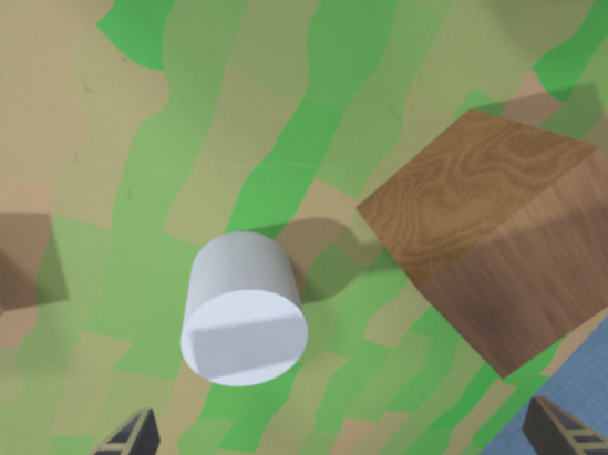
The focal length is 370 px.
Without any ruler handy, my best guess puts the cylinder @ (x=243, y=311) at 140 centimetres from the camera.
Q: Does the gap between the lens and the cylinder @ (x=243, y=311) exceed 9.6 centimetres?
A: yes
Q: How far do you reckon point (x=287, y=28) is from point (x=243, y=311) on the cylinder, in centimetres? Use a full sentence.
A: Measured in 3D, the distance from point (x=243, y=311) on the cylinder to point (x=287, y=28) is 8.9 centimetres.
